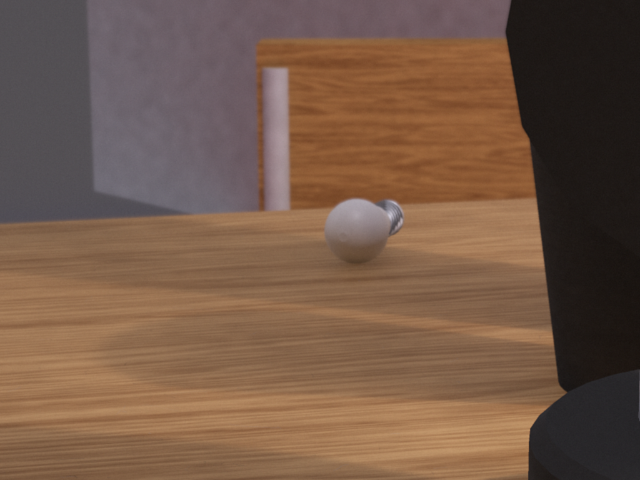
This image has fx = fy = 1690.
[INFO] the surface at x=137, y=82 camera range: 544.7 cm.
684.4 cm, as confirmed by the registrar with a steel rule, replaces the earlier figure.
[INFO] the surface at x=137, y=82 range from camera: 684.4 cm.
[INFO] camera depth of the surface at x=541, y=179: 68.5 cm.
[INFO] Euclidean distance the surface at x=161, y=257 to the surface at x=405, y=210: 19.7 cm.
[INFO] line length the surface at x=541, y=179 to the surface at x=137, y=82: 624.4 cm.
